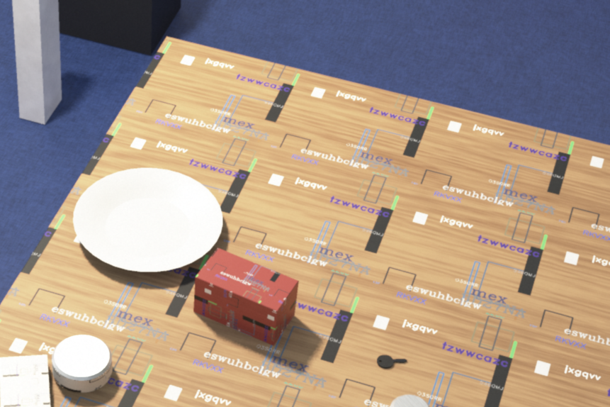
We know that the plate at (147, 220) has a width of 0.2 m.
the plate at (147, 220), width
You said it's 0.2 m.
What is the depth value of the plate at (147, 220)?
Depth: 2.04 m.
